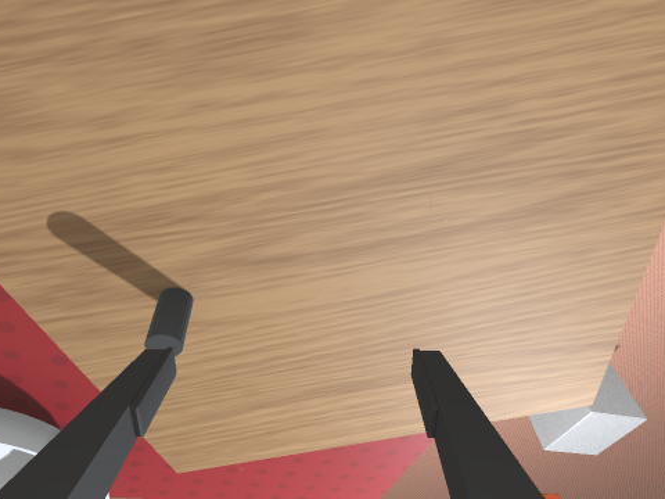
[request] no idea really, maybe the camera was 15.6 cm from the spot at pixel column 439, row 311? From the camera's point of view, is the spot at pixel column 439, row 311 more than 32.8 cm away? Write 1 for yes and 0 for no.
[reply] 0
